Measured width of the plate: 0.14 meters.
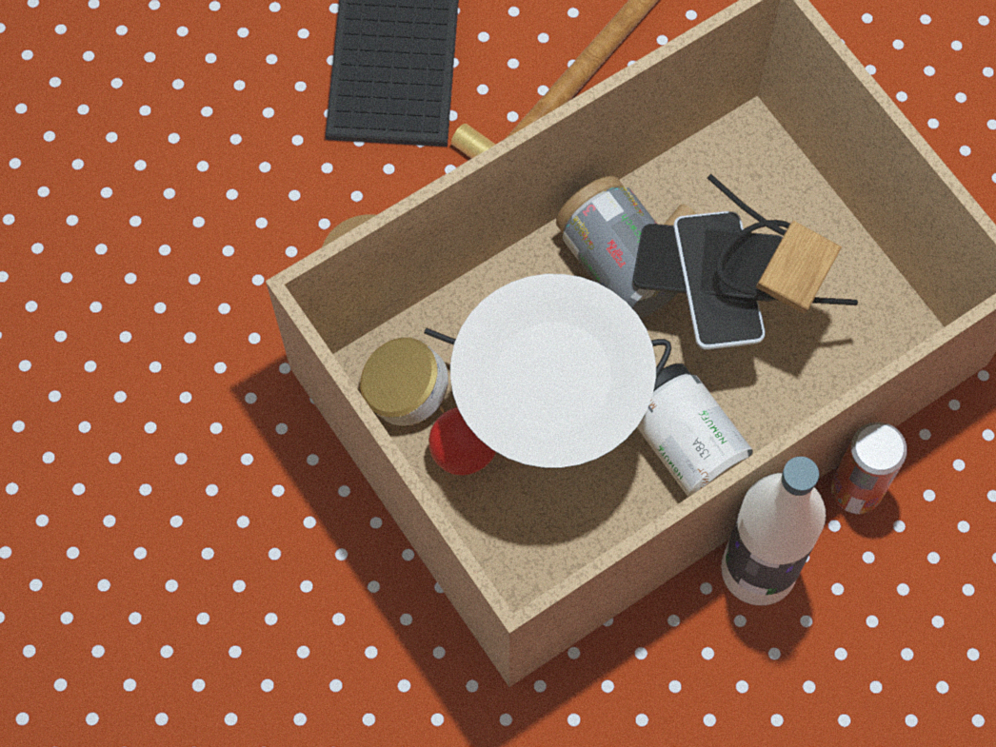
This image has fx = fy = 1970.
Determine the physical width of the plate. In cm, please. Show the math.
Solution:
Real size = 14.0 cm (as stated)
No estimate is needed, so the answer is 14.0 cm.
